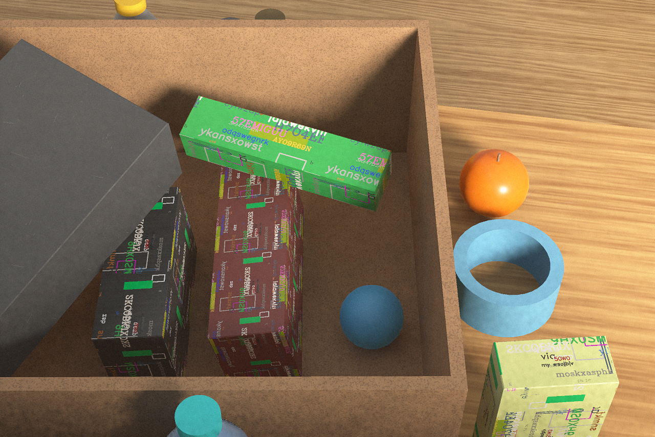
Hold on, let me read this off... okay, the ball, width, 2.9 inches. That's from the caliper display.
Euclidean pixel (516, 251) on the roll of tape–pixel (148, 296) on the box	18.5 inches.
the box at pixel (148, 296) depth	45.7 inches.
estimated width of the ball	2.9 inches.
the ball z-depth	47.7 inches.
